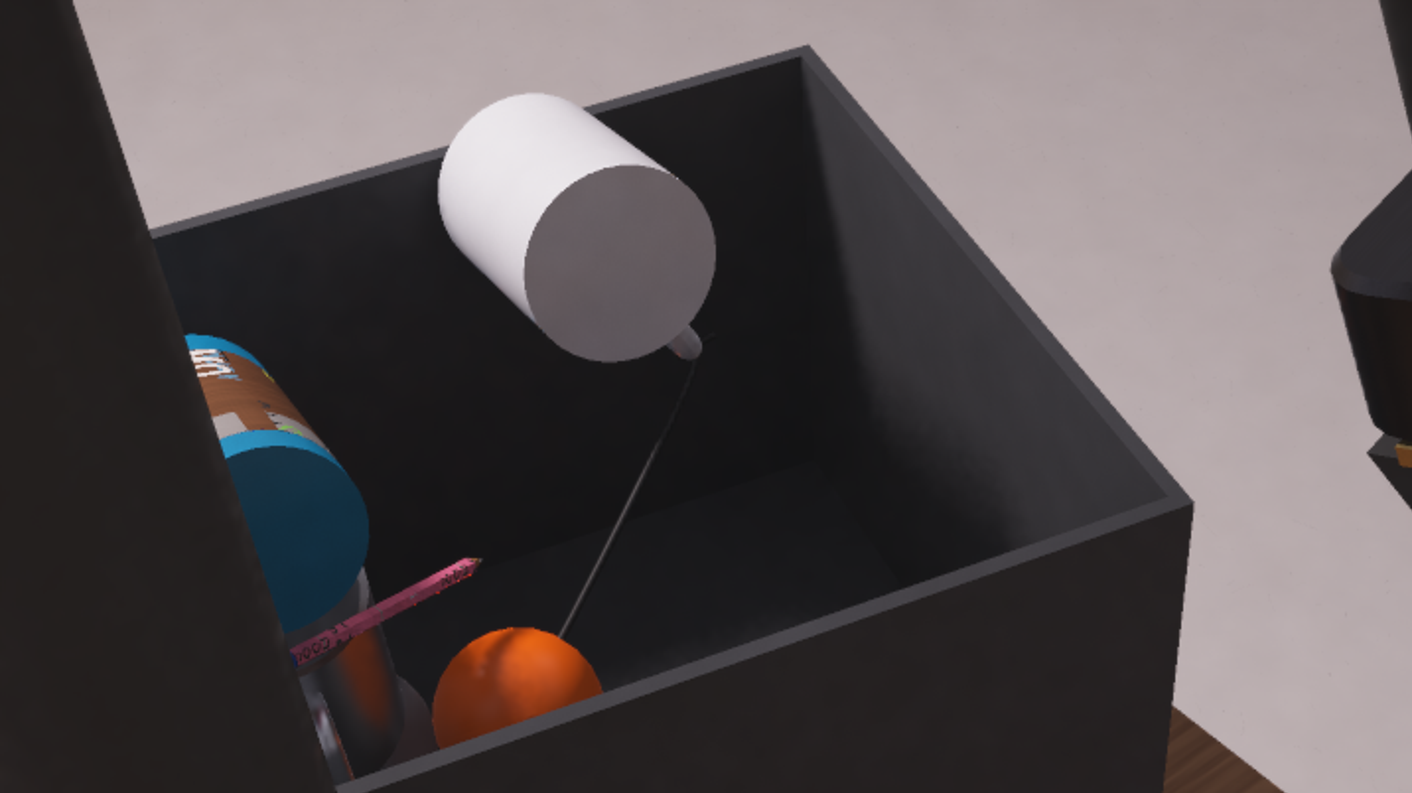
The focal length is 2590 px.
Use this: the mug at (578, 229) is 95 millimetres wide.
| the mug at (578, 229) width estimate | 95 millimetres. |
